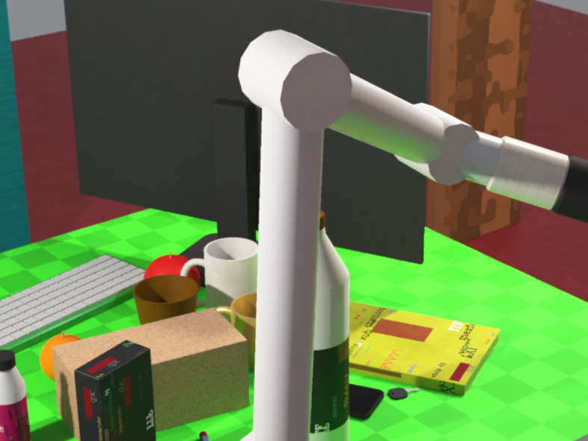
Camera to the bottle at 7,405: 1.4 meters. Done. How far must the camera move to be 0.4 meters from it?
1 meter

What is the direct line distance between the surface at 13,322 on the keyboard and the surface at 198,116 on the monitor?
0.34 meters

